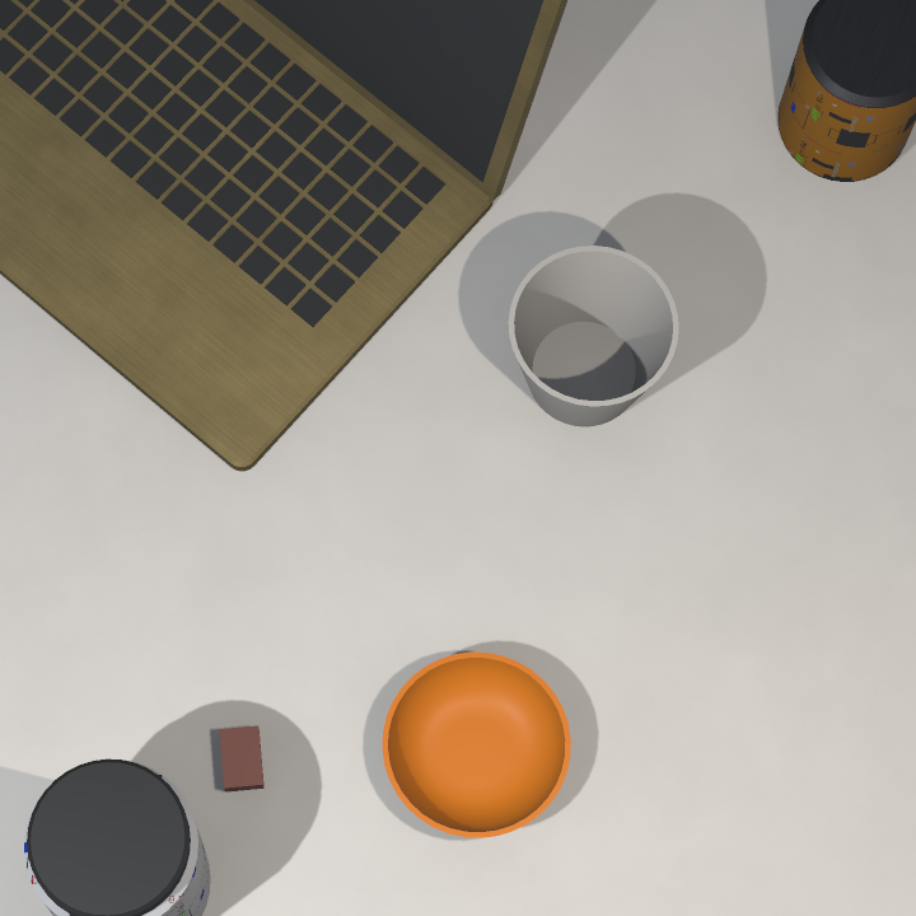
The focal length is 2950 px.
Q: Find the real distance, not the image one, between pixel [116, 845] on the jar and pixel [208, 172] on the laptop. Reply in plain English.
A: Straight-line distance, pixel [116, 845] on the jar to pixel [208, 172] on the laptop: 0.41 meters.
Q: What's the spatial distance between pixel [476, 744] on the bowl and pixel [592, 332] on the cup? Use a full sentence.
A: As the crow flies, pixel [476, 744] on the bowl to pixel [592, 332] on the cup is 0.24 meters.
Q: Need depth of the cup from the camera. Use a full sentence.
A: The range from the camera to the cup is 1.62 meters.
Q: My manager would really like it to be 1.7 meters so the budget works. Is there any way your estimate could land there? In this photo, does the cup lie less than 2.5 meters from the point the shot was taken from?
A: yep
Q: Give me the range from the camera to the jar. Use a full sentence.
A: The z-distance from the camera to the jar is 1.4 meters.
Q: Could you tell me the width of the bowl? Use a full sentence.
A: The physical width of the bowl comes out to 0.1 meters.
